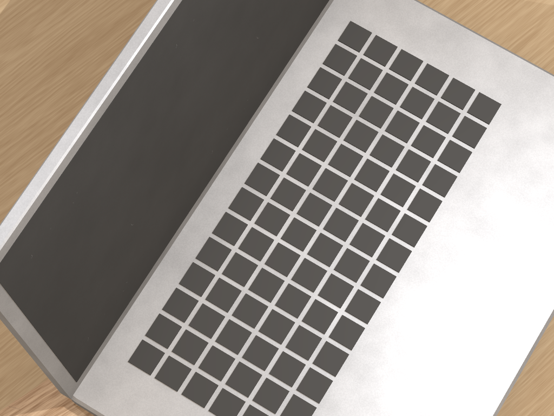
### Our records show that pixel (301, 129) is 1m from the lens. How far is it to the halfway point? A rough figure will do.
0.5m

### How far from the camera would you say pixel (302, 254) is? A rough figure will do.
0.98m

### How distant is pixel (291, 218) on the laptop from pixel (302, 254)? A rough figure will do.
0.02m

